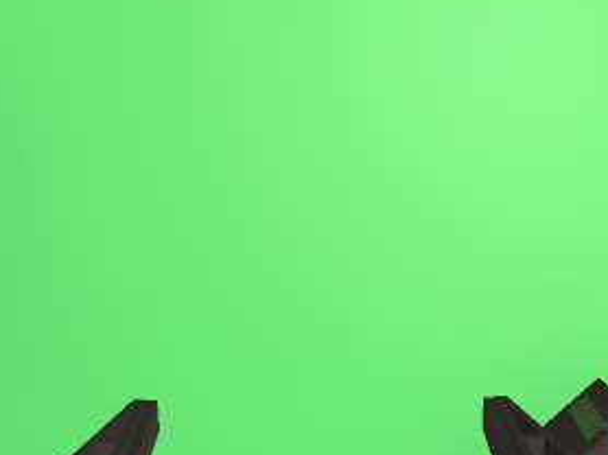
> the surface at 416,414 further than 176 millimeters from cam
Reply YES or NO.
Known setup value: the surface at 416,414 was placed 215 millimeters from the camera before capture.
YES
